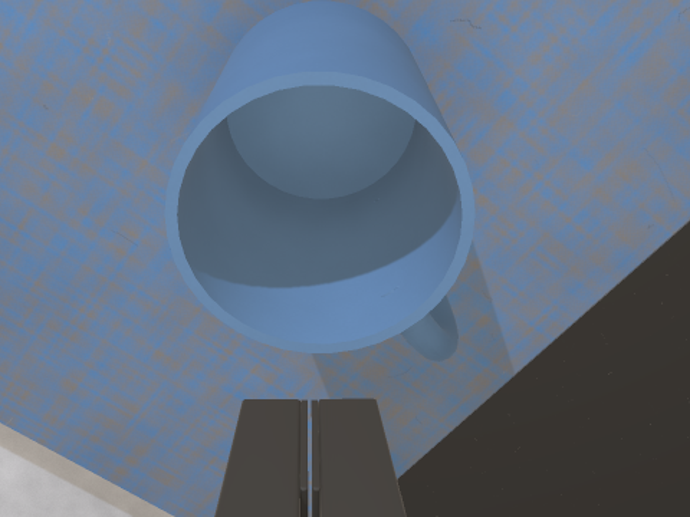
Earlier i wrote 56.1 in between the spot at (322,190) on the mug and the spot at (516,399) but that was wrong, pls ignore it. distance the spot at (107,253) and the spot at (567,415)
It comes to 53.2 in.
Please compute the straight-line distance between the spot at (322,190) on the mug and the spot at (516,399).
roughly 50.3 in
